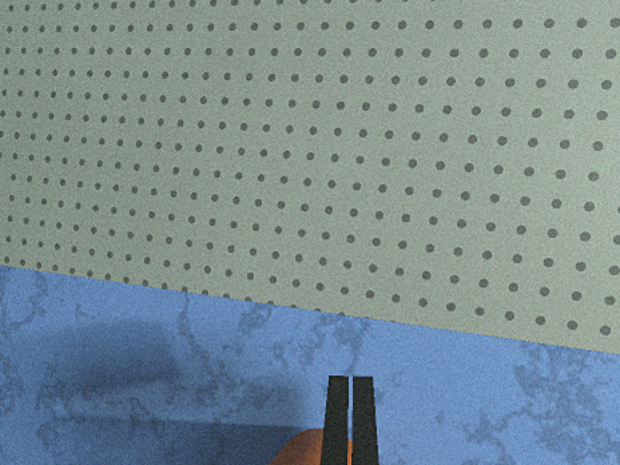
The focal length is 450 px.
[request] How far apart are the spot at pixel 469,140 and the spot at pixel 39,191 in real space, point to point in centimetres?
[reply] 19.2 cm
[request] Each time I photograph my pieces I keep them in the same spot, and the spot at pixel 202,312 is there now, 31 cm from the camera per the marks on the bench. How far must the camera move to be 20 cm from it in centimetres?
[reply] 11 cm
